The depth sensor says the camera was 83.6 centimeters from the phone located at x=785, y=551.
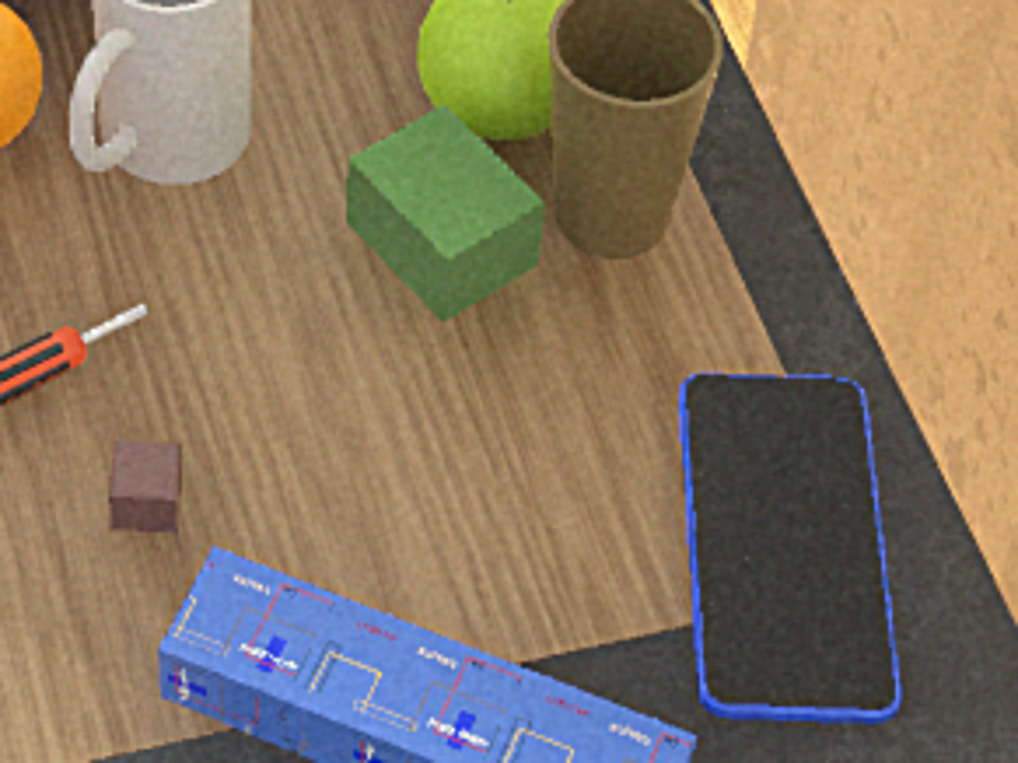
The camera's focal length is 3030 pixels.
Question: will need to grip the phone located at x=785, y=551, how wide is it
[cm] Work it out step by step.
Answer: Distance ≈ 83.6 cm (your figure)
Edges: (692, 555), (884, 542)
Span in the image = √((884 − 692)² + (555 − 542)²) = 192 px
True span = distance × span in the image / focal length = 83.6 × 192 / 3030 = 5.3 cm
